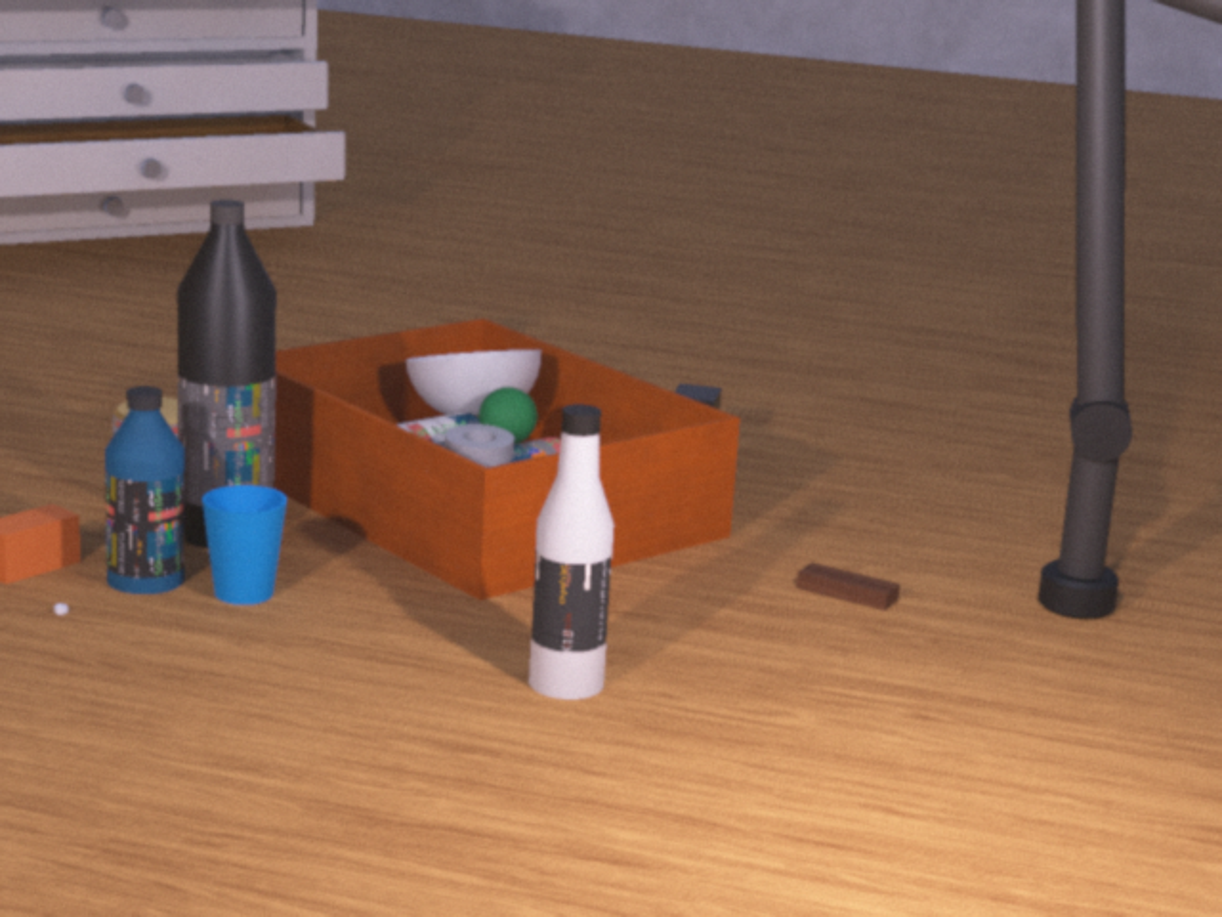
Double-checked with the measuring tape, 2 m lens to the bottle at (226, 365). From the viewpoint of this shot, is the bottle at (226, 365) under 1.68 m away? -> no
